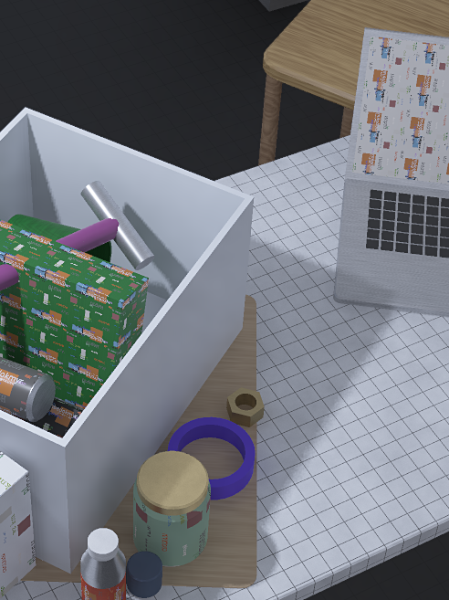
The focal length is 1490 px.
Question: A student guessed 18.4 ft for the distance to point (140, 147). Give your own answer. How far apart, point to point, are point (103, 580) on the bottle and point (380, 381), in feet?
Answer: 1.5

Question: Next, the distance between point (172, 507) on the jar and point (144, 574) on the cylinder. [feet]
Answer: 0.3

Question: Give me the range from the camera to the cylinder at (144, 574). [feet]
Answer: 5

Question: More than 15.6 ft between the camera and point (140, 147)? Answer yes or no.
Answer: no

